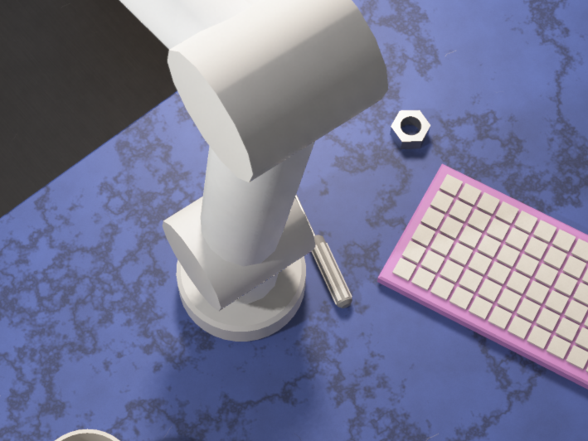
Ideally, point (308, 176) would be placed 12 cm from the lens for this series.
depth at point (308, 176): 128 cm
